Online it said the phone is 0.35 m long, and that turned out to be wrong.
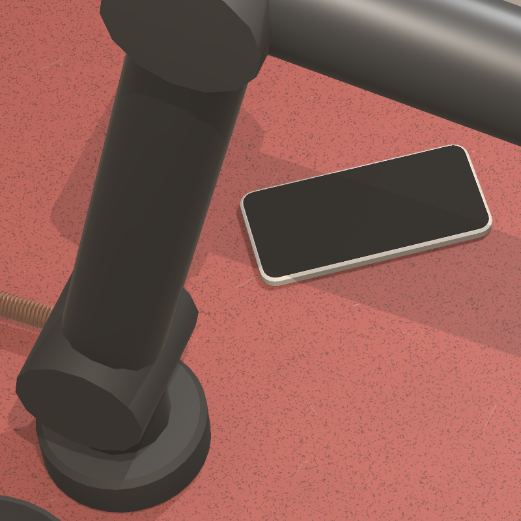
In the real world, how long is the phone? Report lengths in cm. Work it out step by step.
Distance ≈ 172.8 cm
Endpoints: (250, 242), (480, 186)
Span in pixels = √((480 - 250)² + (242 - 186)²) = 237 px
Focal length ≈ 2680 px
Actual span = distance × span in pixels / focal length = 172.8 × 237 / 2680 = 15.3 cm
